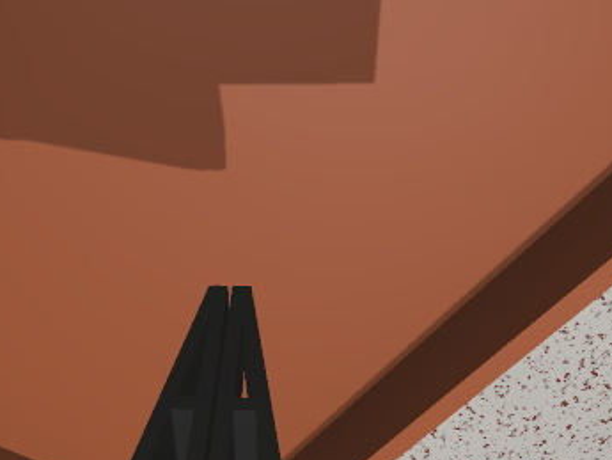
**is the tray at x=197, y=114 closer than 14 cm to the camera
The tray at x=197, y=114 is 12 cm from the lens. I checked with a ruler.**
Yes

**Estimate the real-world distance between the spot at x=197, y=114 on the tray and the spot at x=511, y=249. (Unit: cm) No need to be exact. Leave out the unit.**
6

